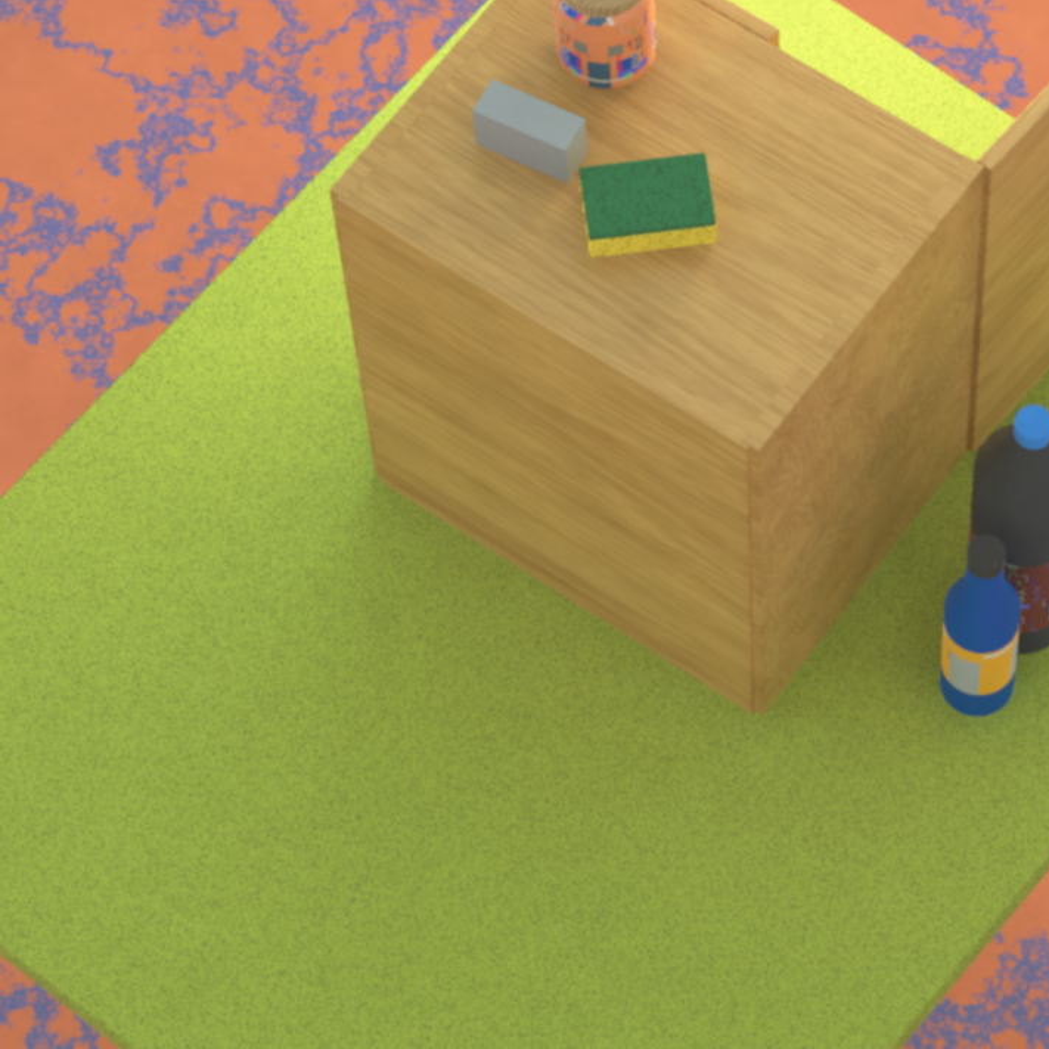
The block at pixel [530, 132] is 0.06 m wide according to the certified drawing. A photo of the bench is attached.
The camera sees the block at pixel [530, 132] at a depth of 4.17 m.
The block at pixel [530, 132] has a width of 0.06 m.
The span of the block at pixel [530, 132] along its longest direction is 0.1 m.
